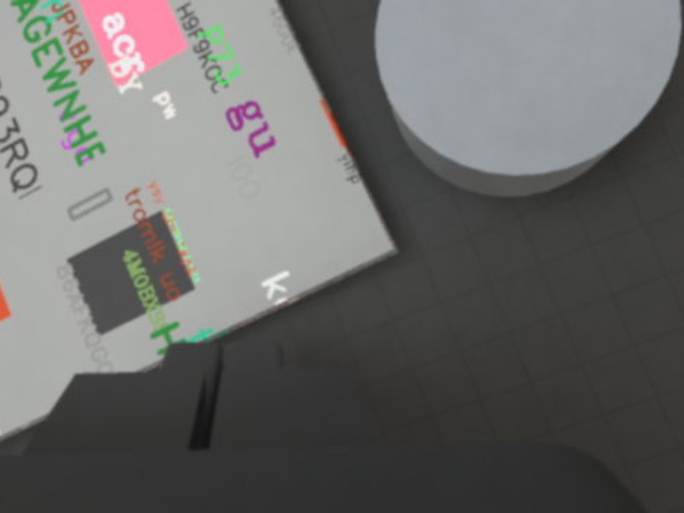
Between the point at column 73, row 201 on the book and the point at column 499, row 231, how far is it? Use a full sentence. From the point at column 73, row 201 on the book to the point at column 499, row 231 it is 4.5 in.
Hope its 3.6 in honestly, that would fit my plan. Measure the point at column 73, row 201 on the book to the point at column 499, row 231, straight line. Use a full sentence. As the crow flies, the point at column 73, row 201 on the book to the point at column 499, row 231 is 4.5 in.
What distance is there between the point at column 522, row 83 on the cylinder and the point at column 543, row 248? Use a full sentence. Going straight from the point at column 522, row 83 on the cylinder to the point at column 543, row 248 covers 2 in.
